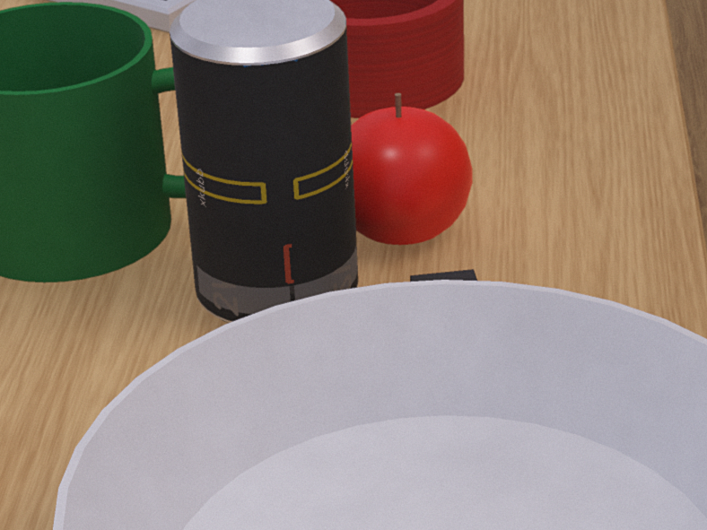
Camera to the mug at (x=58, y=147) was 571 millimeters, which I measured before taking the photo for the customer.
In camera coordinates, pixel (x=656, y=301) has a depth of 571 millimeters.
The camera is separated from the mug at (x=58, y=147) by 571 millimeters.
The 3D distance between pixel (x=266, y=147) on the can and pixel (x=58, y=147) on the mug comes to 76 millimeters.
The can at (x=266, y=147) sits 530 millimeters from the camera.
